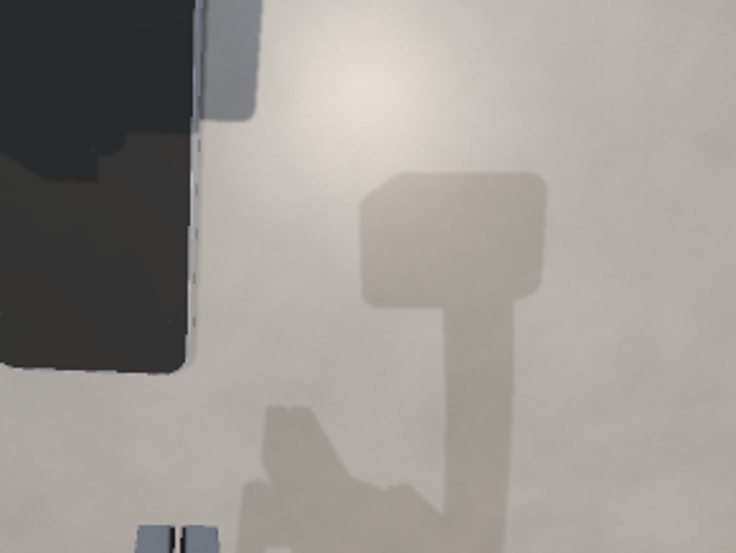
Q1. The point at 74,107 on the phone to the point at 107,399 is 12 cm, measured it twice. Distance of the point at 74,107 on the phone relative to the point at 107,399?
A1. 12 cm

